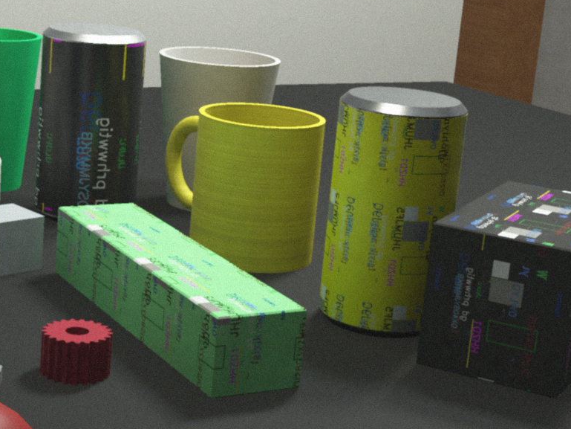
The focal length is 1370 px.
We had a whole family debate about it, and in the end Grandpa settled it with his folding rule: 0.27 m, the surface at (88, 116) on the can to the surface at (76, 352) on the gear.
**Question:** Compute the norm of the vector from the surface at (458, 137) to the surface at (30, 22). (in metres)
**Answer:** 0.706 m

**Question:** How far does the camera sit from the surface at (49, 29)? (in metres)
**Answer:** 0.853 m

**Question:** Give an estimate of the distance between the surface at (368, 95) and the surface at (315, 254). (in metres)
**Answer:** 0.172 m

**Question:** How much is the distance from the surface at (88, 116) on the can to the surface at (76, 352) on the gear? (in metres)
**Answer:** 0.27 m

